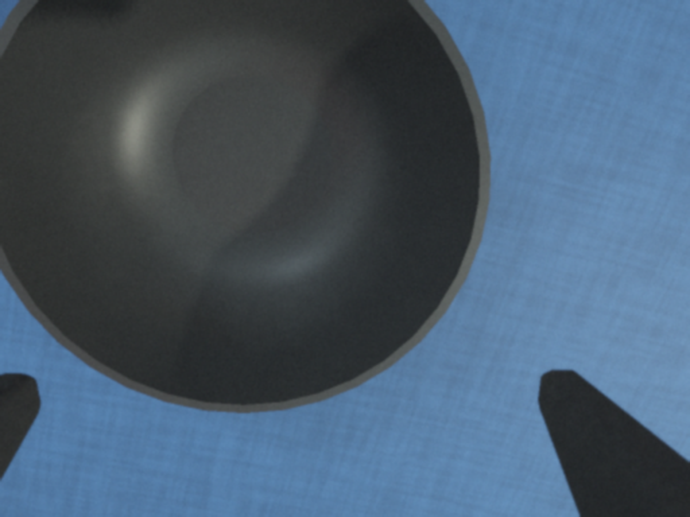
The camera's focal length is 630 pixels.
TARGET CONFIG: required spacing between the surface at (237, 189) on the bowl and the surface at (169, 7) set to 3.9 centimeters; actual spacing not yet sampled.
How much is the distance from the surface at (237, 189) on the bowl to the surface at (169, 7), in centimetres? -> 6.3
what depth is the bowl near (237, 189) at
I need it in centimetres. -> 22.1
